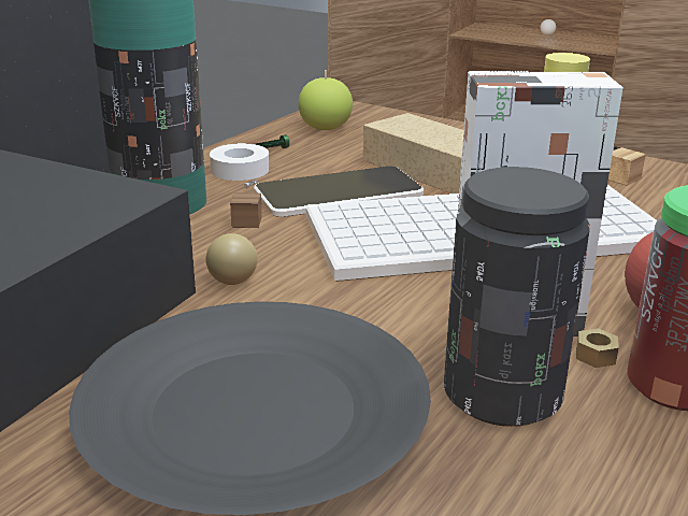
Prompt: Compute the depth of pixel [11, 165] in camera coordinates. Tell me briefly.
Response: Close to 0.648 m.

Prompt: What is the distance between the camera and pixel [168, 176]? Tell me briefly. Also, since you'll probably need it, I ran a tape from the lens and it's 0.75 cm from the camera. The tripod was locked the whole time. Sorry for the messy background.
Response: 0.75 cm can't be right. It looks like about 0.752 m.

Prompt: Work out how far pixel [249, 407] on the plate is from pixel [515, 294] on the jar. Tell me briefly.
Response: I'd say 0.174 m.

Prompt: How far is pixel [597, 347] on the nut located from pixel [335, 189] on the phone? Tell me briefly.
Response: Just about 0.341 m.

